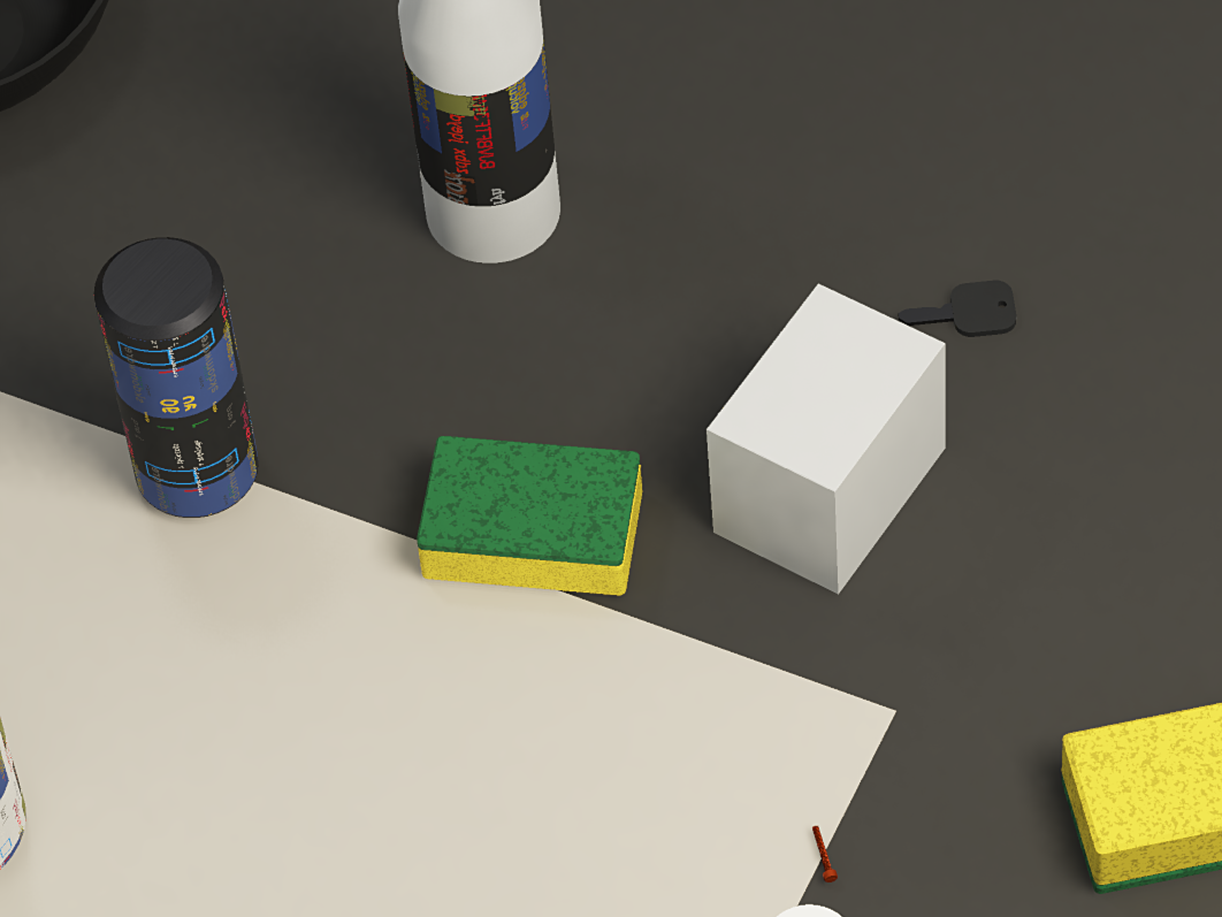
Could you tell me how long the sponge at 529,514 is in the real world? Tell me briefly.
Approximately 0.09 metres.
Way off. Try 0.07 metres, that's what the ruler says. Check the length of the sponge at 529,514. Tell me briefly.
0.07 metres end to end.
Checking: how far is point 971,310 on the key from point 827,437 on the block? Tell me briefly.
0.12 metres
